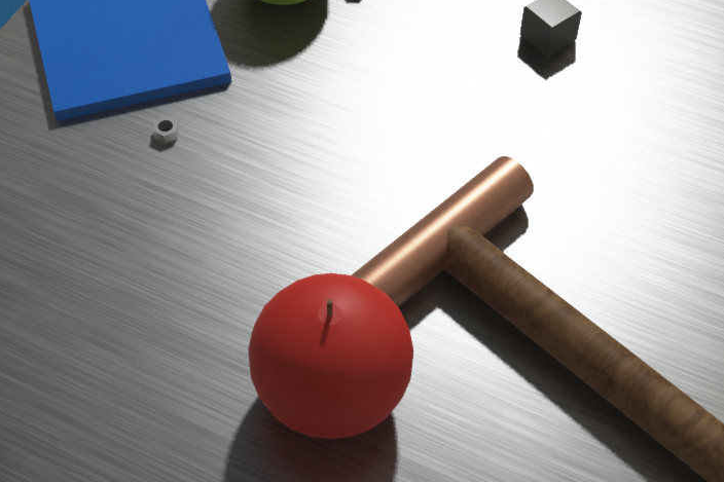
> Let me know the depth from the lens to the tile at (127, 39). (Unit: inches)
29.1 inches
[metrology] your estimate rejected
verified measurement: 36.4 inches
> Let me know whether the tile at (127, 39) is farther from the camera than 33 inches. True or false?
true
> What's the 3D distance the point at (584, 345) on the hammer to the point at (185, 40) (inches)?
14.7 inches
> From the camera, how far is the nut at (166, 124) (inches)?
34.8 inches
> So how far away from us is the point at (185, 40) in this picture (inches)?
36.4 inches
